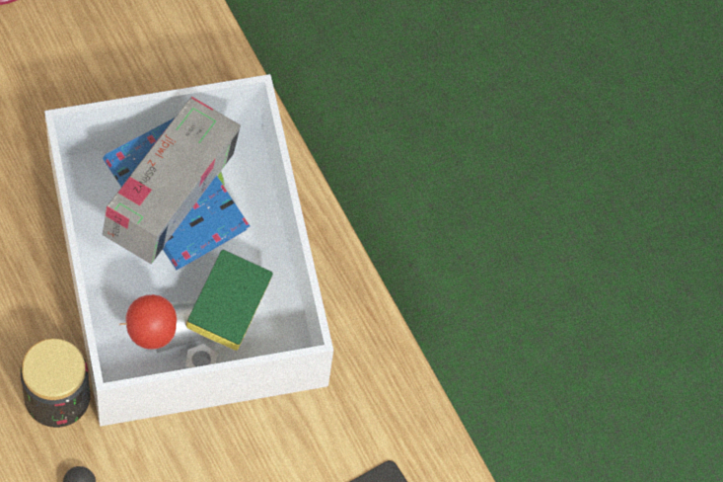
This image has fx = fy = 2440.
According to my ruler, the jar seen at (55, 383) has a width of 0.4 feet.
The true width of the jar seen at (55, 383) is 0.4 feet.
